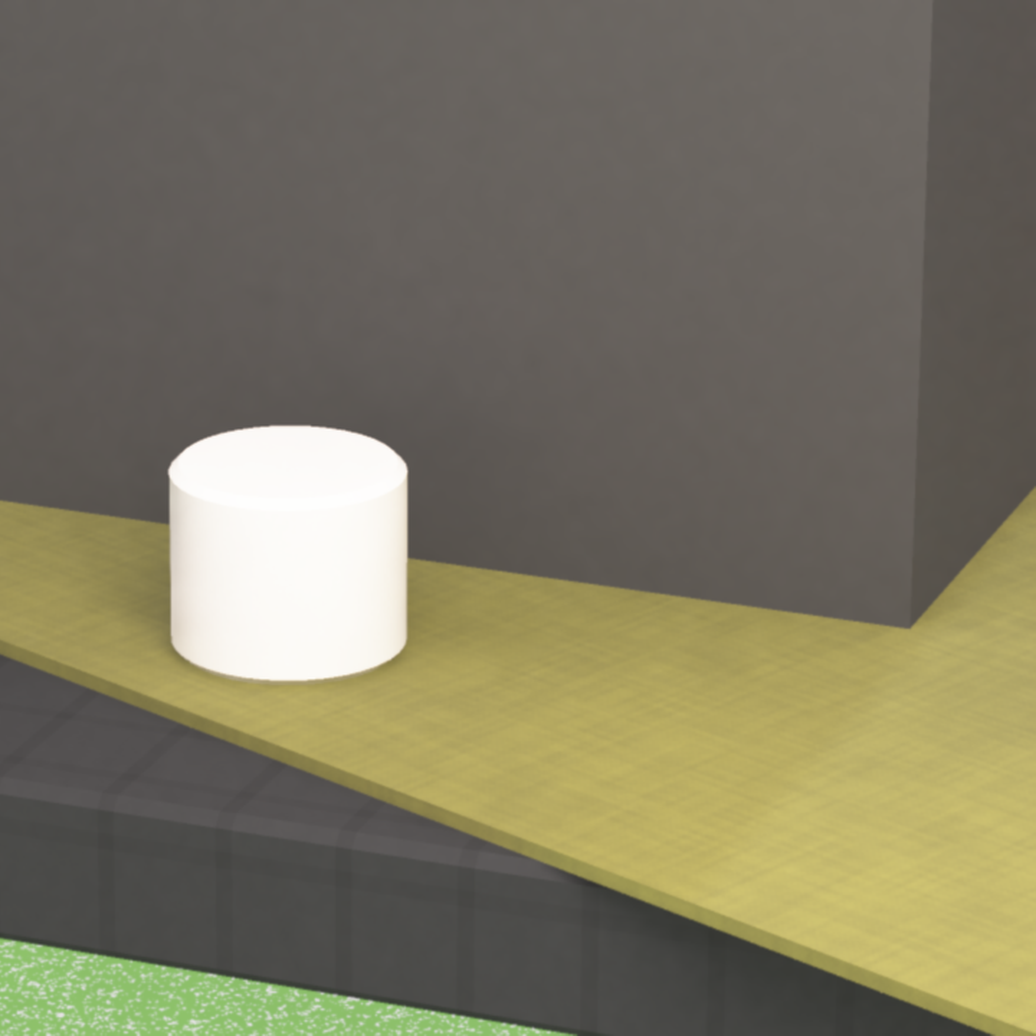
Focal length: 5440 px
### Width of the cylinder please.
3.8 centimetres

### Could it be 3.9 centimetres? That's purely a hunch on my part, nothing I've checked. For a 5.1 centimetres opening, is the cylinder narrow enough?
Yep

